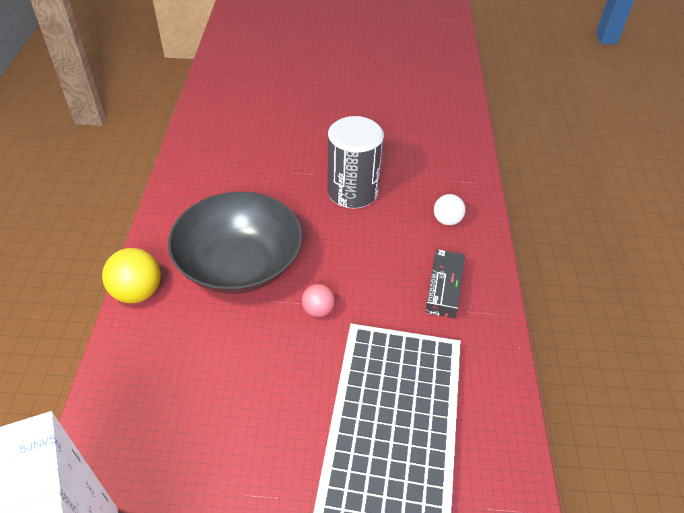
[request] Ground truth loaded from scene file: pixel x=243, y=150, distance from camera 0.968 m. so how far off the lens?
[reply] 0.968 m
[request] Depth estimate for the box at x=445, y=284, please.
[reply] about 0.776 m
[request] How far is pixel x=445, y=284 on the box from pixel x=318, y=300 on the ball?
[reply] about 0.161 m
